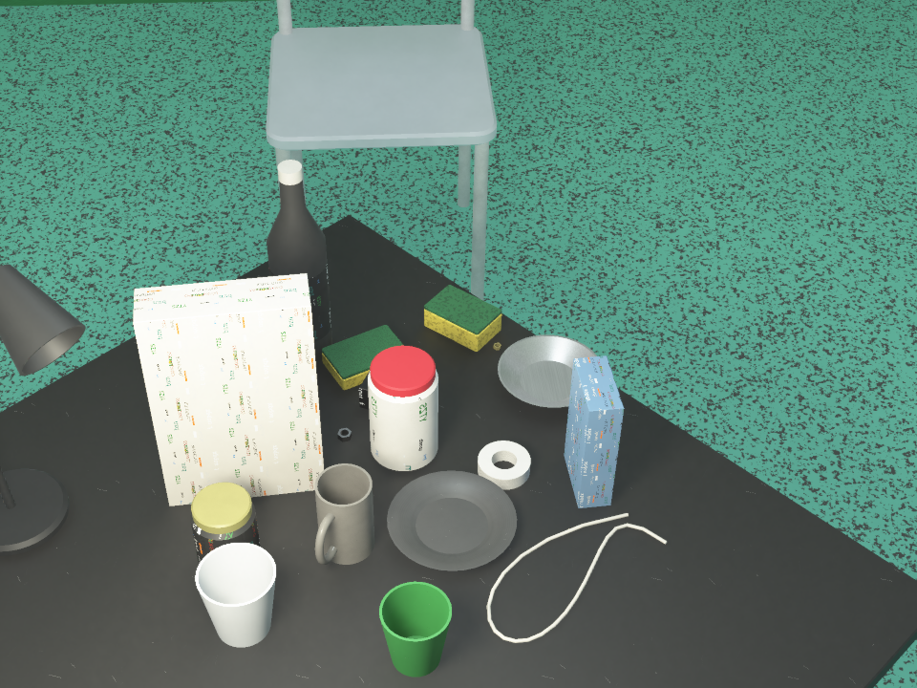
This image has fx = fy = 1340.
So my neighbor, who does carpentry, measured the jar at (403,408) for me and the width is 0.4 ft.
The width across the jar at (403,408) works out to 0.4 ft.
